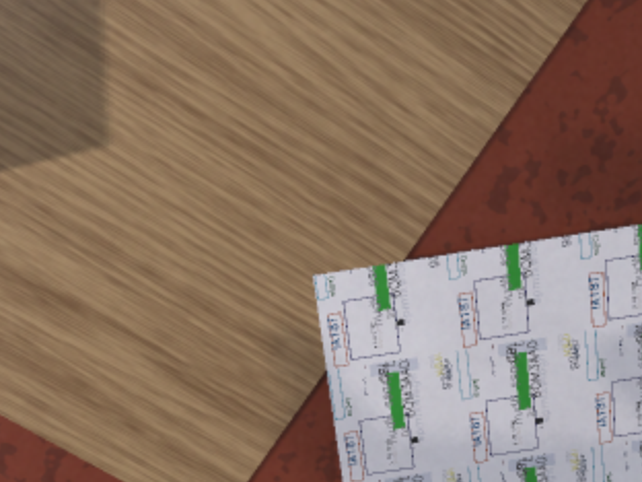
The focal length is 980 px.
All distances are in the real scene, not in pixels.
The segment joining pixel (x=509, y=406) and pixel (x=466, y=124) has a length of 116 mm.
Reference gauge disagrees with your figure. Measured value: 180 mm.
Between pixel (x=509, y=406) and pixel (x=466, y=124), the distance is 180 mm.
